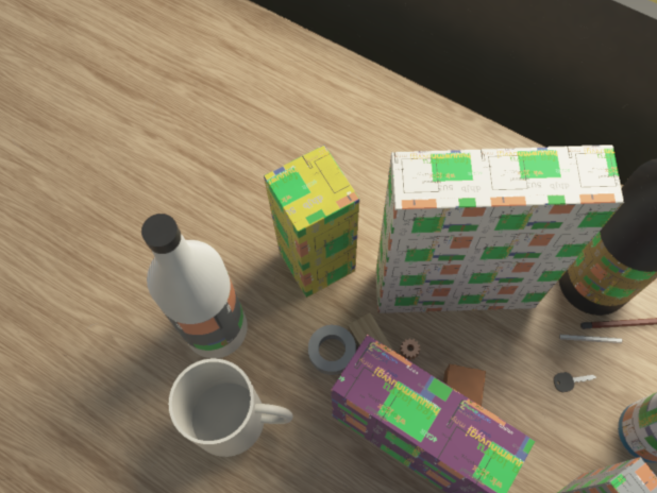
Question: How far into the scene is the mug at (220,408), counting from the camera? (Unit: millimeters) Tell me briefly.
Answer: Along the camera's viewing axis, the mug at (220,408) is 854 mm out.

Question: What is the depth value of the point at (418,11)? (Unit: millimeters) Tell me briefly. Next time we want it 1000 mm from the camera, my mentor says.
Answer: The range from the camera to the point at (418,11) is 1023 mm.

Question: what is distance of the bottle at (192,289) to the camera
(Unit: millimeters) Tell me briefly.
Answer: The distance from the camera to the bottle at (192,289) is 687 mm.

